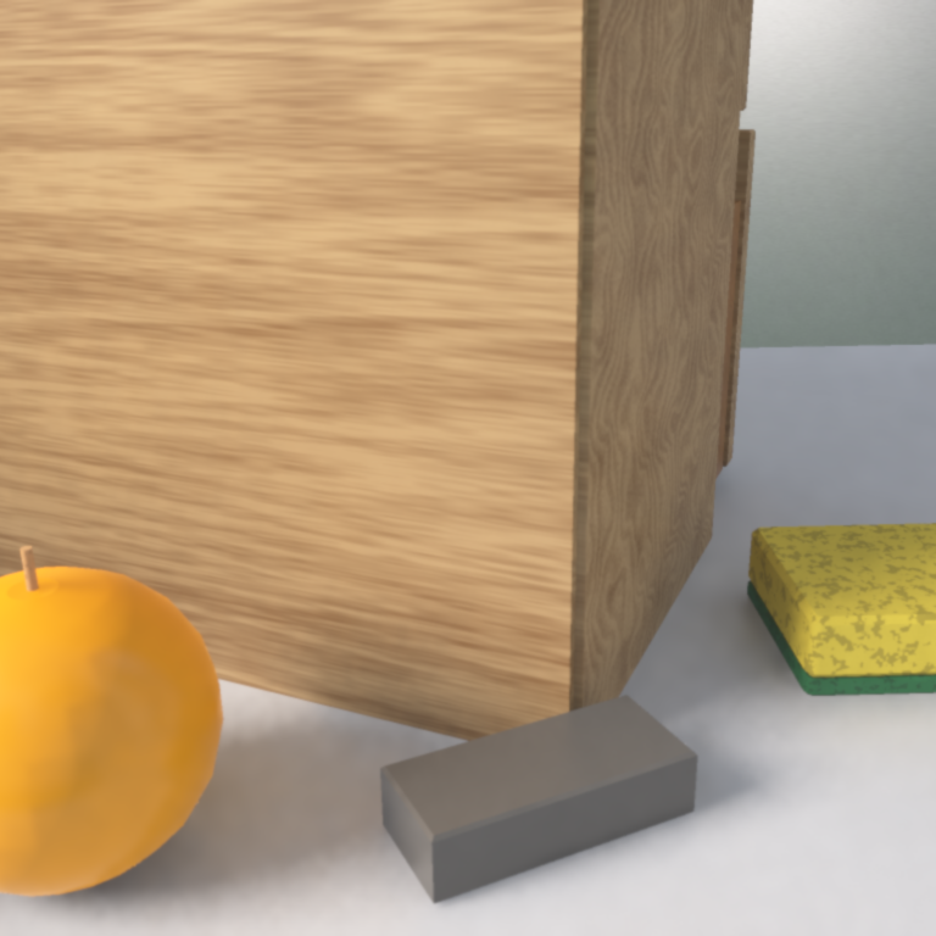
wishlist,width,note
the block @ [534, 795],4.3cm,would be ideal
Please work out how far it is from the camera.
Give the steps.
Physical size ≈ 3.4 cm
Edge pixels: (518, 727), (564, 857)
Apparent size = √((564 - 518)² + (857 - 727)²) = 138 px
Focal length ≈ 1100 px
Depth = focal length · physical size / apparent size = 1100 · 3.4 / 138 = 27.1 cm
